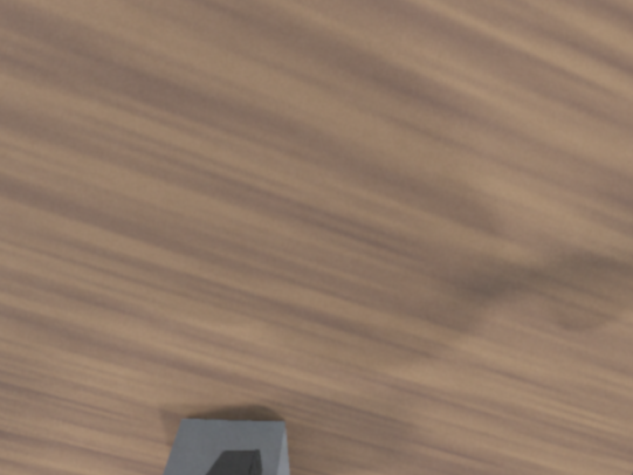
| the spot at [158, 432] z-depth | 20.4 cm |
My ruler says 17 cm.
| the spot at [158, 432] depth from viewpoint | 17 cm |
